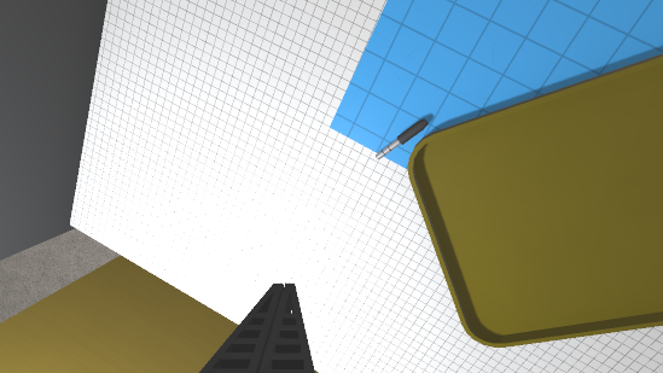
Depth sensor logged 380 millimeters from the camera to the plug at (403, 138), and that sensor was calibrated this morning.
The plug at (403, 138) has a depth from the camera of 380 millimeters.
